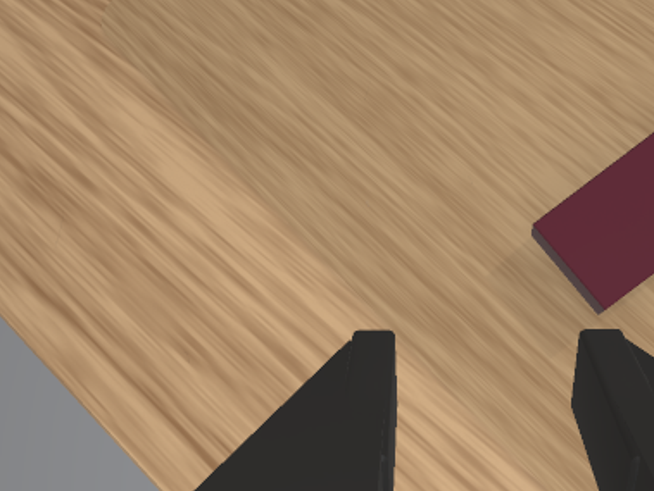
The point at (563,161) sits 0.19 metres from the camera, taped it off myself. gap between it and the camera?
0.19 metres
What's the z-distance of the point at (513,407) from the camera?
0.181 metres
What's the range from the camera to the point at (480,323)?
0.189 metres
